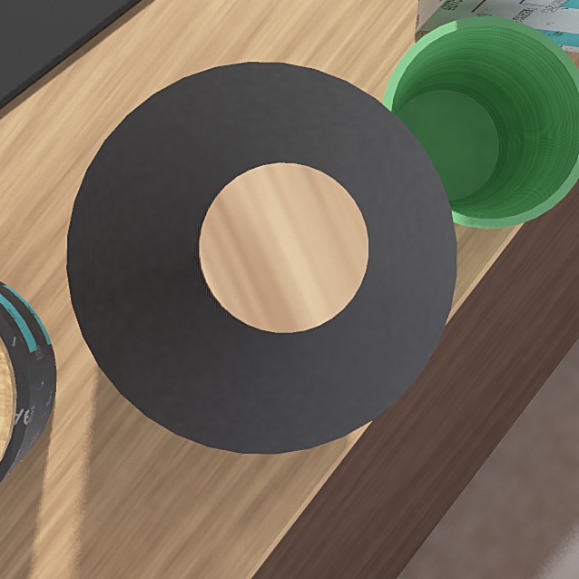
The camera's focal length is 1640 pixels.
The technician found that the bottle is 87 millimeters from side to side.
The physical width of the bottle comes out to 87 millimeters.
